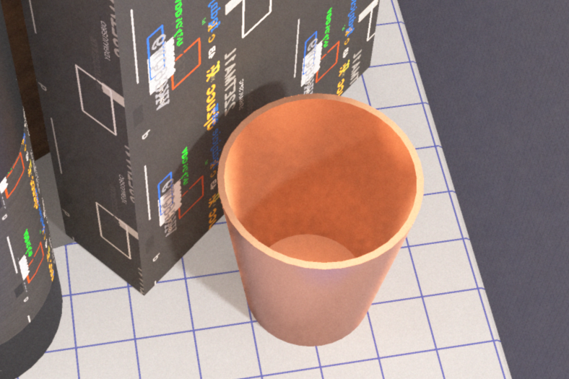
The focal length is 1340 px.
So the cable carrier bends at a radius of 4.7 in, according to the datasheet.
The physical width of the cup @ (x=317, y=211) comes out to 3.4 in.
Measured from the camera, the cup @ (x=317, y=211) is 26.1 in away.
